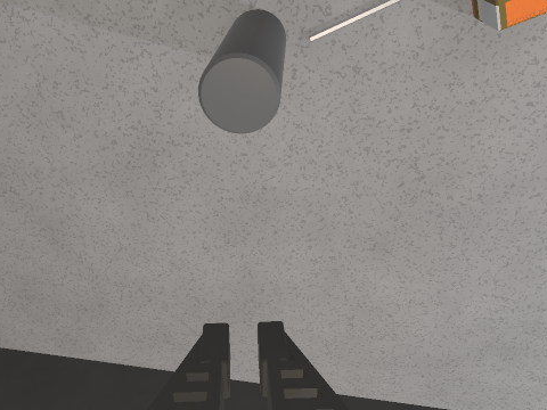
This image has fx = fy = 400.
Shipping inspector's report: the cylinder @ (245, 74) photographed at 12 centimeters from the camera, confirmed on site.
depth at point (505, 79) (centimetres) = 18.9
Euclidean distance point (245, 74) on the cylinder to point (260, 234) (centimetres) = 14.2
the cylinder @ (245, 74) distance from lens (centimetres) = 12
